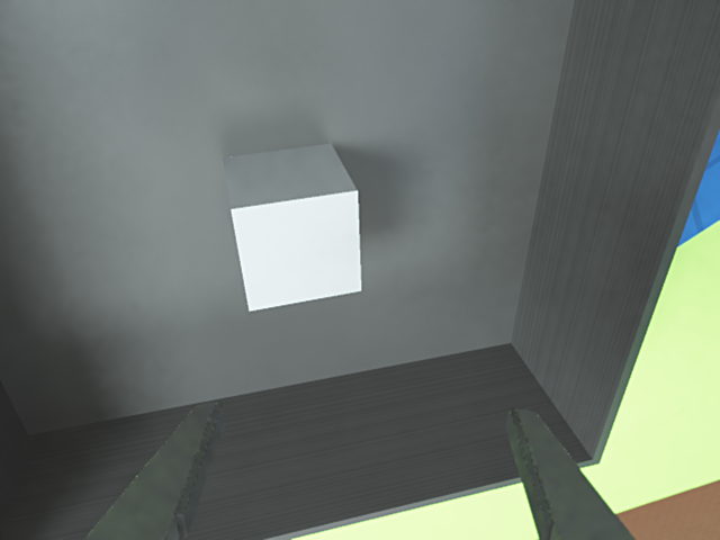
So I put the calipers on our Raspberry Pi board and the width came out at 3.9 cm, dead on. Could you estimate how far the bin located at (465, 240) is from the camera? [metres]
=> Its depth is about 0.25 m.
